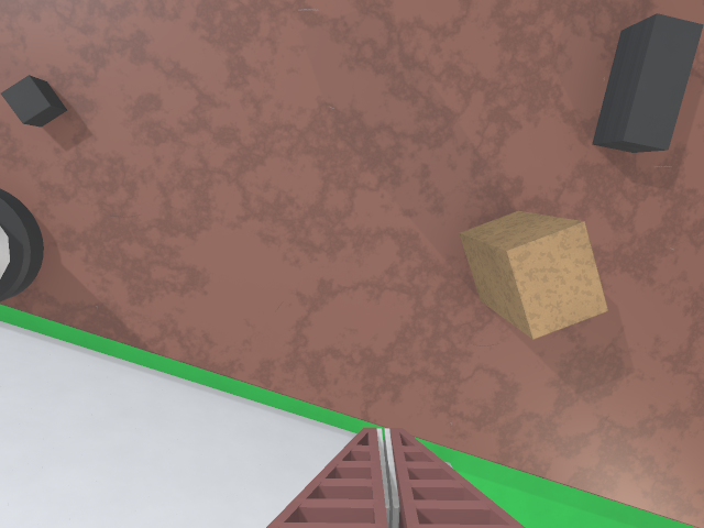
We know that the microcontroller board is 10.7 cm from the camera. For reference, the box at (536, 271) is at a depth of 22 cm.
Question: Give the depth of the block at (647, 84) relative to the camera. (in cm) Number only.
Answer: 25.3

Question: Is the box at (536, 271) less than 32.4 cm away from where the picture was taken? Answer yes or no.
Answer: Yes

